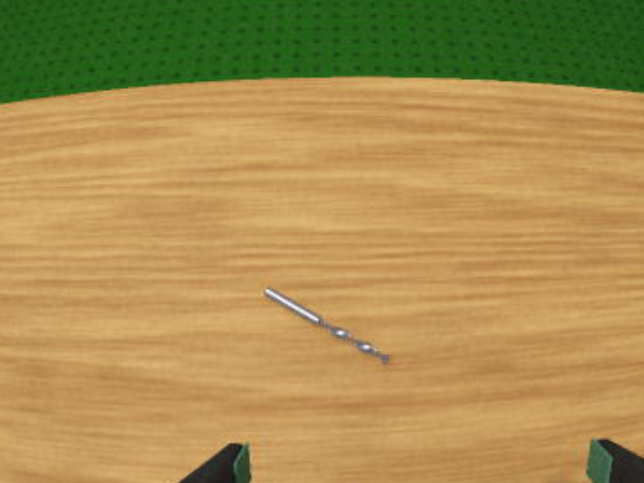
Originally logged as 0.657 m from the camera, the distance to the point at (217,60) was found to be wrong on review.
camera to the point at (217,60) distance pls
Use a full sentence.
The point at (217,60) is at a depth of 1.364 m.
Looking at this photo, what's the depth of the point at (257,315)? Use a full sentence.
The z-distance from the camera to the point at (257,315) is 0.292 m.
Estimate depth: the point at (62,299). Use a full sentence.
Along the camera's viewing axis, the point at (62,299) is 0.298 m out.
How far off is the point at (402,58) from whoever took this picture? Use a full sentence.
The point at (402,58) sits 1.353 m from the camera.
